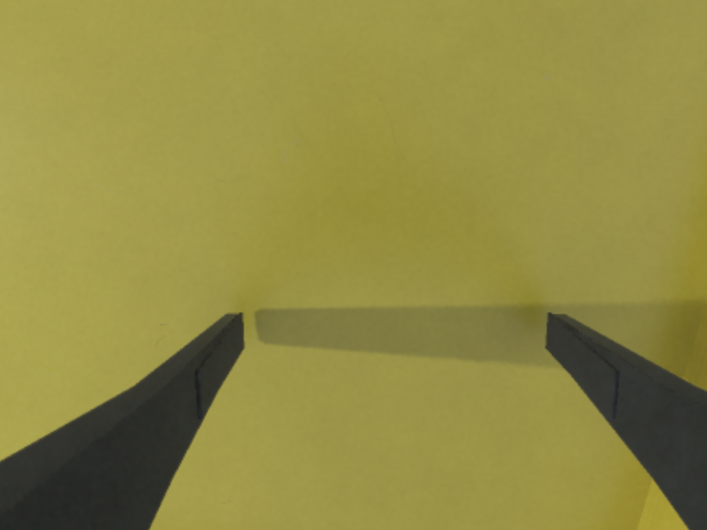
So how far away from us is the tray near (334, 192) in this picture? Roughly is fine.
About 0.15 meters

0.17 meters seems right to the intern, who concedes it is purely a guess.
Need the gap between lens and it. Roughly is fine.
About 0.15 meters

